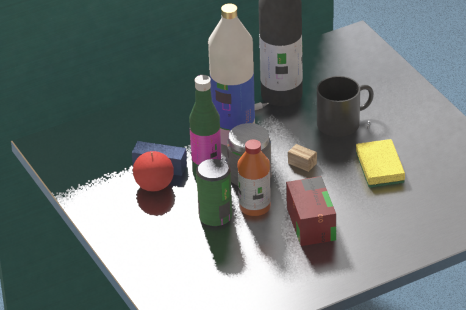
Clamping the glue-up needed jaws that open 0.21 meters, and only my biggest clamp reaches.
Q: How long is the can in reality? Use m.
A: 0.13
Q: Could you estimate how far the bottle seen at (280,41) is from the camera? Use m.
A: 3.99
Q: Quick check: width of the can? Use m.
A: 0.07
